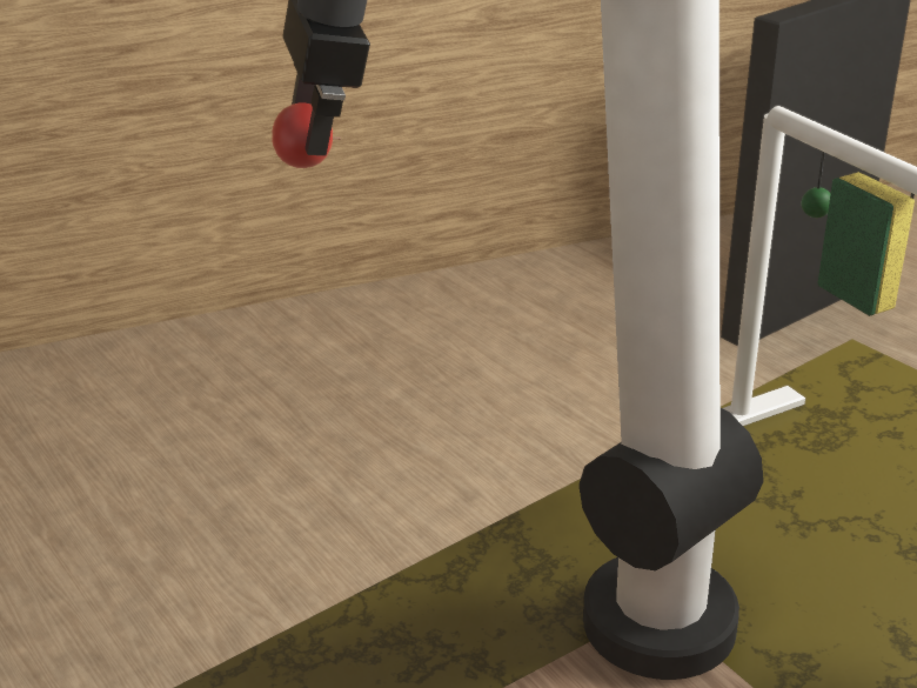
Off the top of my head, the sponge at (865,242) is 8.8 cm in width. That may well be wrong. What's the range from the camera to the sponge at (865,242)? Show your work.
Actual size ≈ 7.4 cm
Edge pixels: (824, 237), (904, 251)
Apparent size = √((904 - 824)² + (251 - 237)²) = 81 px
Focal length ≈ 1210 px
Distance from the camera = focal length × actual size / apparent size = 1210 × 7.4 / 81 = 110.5 cm
